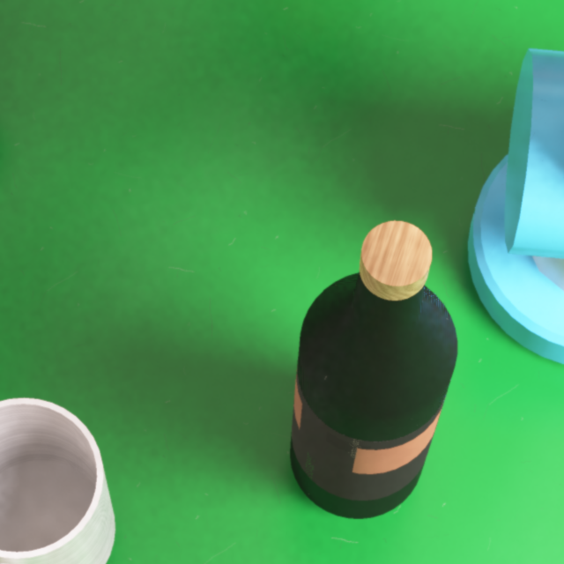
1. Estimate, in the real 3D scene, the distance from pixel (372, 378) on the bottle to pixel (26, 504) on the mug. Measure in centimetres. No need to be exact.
28
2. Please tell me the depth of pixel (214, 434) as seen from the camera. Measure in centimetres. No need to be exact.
113
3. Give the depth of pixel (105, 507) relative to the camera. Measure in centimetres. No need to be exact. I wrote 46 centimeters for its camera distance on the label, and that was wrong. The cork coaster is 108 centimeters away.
103
